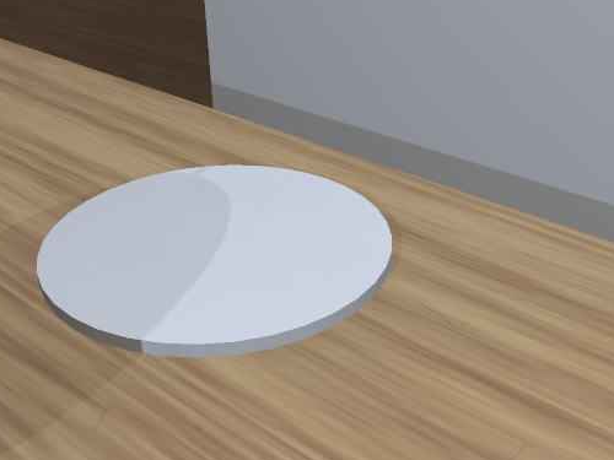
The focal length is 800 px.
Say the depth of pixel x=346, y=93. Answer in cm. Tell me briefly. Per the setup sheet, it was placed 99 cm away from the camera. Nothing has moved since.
The camera sees pixel x=346, y=93 at a depth of 99 cm.
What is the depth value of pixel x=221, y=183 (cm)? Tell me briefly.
Measured from the camera, pixel x=221, y=183 is 36.2 cm away.
